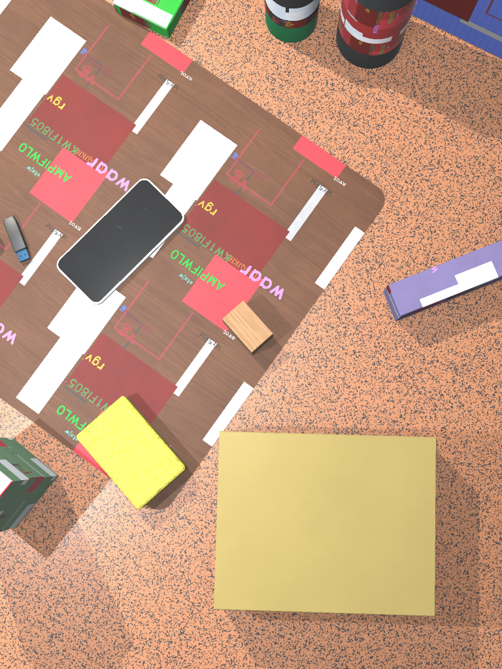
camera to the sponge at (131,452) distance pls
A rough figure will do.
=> about 1.08 m
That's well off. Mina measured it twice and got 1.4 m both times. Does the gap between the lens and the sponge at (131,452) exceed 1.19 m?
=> yes
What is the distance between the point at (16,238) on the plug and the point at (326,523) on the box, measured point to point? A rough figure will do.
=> about 0.6 m
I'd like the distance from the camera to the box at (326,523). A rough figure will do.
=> about 1.32 m
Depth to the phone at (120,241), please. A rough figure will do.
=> about 1.47 m
